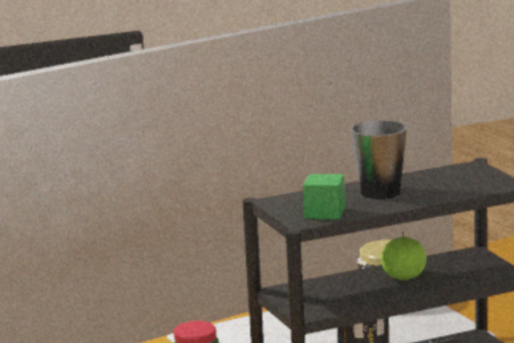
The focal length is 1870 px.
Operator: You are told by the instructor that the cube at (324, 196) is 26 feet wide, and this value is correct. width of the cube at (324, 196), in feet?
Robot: Roughly 0.2 feet. The 26 feet figure must have the wrong number or unit.
